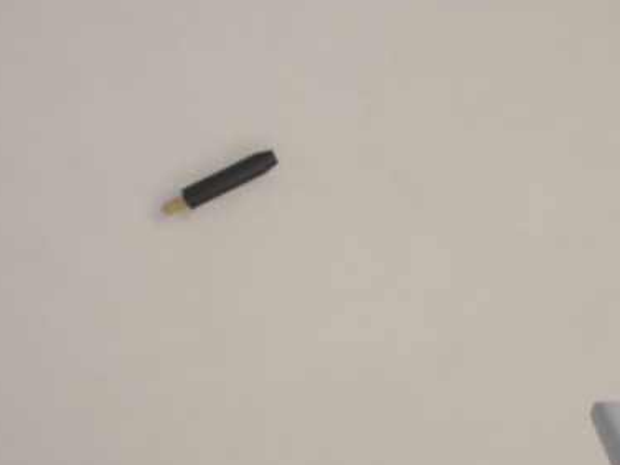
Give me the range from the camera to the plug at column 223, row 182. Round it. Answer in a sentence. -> Seen from the camera, the plug at column 223, row 182 lies at a depth of 29 centimetres.
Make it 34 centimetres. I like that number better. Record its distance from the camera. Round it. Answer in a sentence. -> The plug at column 223, row 182 is at a depth of 29 centimetres.
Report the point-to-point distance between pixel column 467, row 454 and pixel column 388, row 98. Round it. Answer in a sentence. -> The direct distance between pixel column 467, row 454 and pixel column 388, row 98 works out to 15 centimetres.
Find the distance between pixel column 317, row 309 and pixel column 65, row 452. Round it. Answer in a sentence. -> As the crow flies, pixel column 317, row 309 to pixel column 65, row 452 is 13 centimetres.
